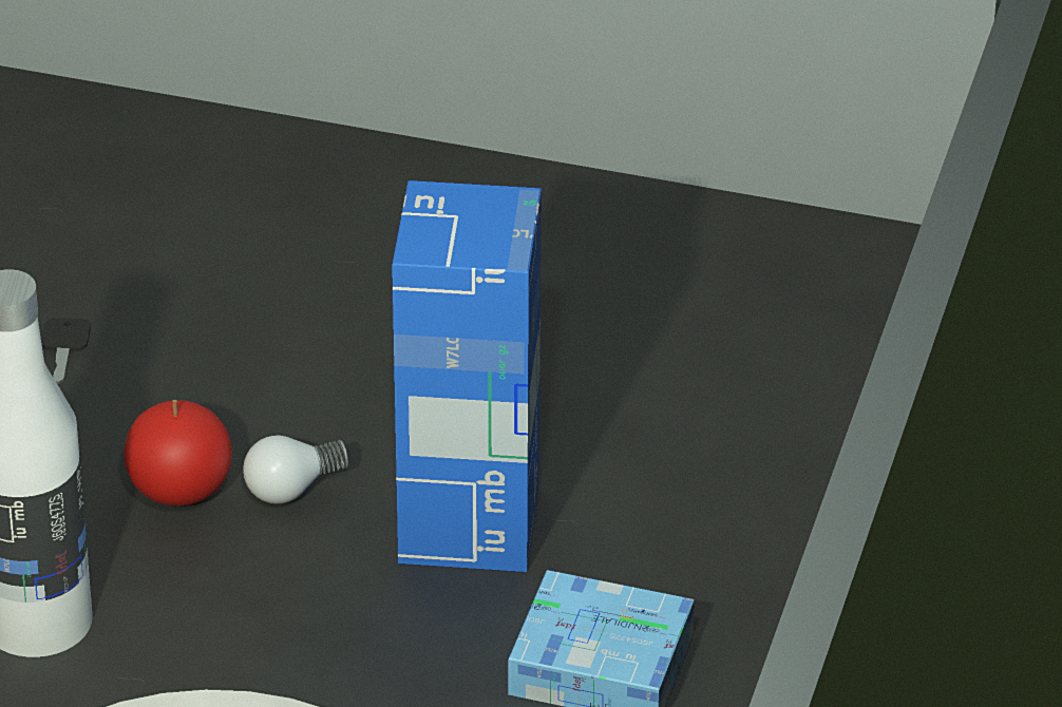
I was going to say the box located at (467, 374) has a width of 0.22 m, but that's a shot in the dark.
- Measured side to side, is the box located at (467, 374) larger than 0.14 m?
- No
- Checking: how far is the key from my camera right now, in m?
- The camera sees the key at a depth of 2.58 m.
